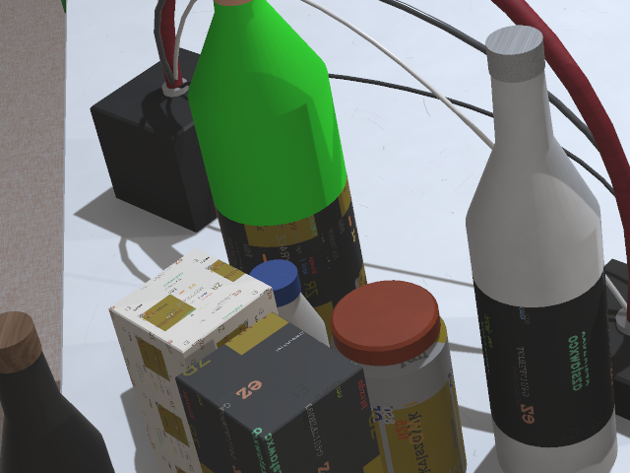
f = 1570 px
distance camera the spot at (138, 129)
~48.4 inches

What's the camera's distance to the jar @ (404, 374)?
~35.8 inches

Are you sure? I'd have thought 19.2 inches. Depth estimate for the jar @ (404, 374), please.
~35.8 inches

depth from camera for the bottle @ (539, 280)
~34.3 inches

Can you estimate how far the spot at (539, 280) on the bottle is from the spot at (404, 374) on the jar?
~3.9 inches

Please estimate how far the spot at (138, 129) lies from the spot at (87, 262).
~4.5 inches

